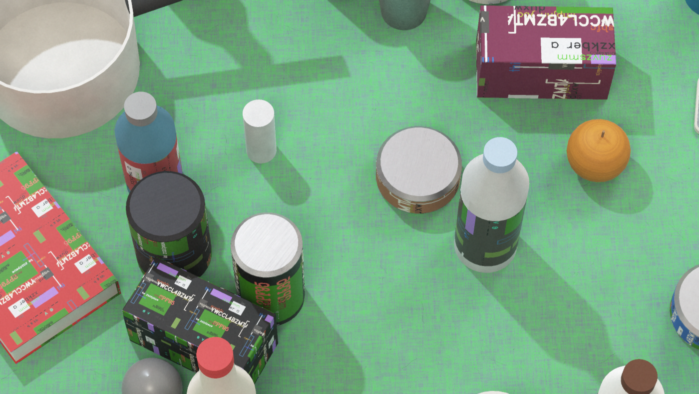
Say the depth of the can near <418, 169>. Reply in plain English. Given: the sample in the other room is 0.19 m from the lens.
In camera coordinates, the can near <418, 169> has a depth of 1.81 m.

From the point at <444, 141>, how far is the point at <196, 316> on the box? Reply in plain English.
The Euclidean distance from the point at <196, 316> on the box to the point at <444, 141> measures 0.32 m.

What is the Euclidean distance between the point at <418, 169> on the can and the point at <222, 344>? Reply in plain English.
Taking depth into account, the point at <418, 169> on the can and the point at <222, 344> are 0.37 m apart.

